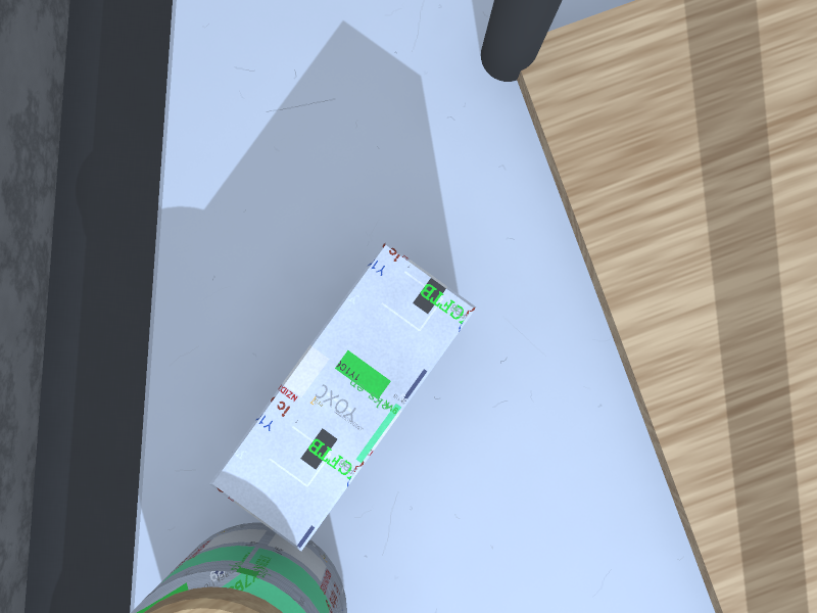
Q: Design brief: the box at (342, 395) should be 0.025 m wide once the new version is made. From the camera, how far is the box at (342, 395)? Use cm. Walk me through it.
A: Actual size ≈ 3.3 cm
Edges: (297, 363), (388, 429)
Apparent size = √((388 − 297)² + (429 − 363)²) = 112 px
Focal length ≈ 900 px
Depth = focal length × actual size / apparent size = 900 × 3.3 / 112 = 26.5 cm
